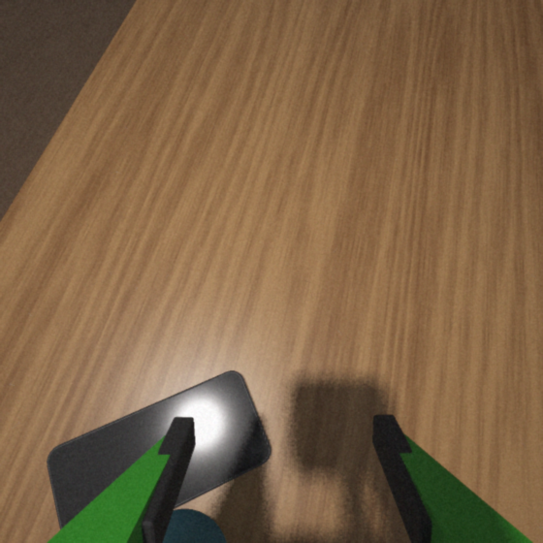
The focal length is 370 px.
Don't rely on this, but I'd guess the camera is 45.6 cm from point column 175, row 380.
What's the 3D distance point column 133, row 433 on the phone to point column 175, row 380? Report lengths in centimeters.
It's about 4.7 cm.
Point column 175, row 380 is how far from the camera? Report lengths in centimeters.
Somewhere near 29.4 cm.
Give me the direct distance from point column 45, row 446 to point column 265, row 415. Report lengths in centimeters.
16.3 cm
